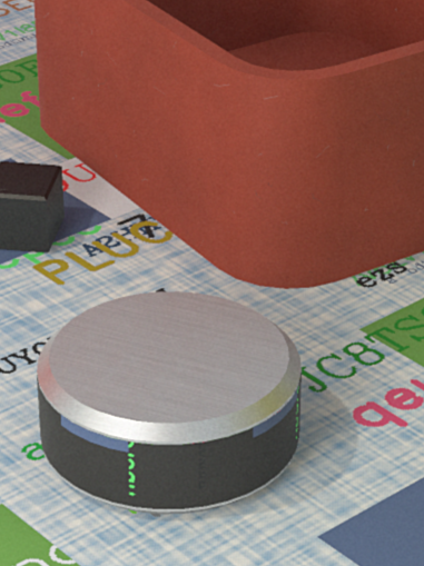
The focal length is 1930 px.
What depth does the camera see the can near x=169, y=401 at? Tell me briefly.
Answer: About 59.6 cm from the camera.
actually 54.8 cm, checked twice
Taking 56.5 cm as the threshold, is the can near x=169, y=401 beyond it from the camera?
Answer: No.
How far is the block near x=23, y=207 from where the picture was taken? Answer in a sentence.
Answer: That's 67.4 cm.
